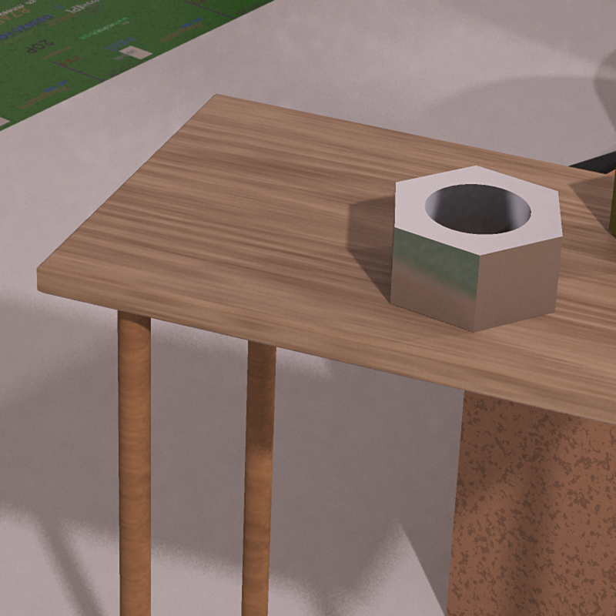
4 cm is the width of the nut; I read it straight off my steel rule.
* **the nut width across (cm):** 4
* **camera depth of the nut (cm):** 54.3
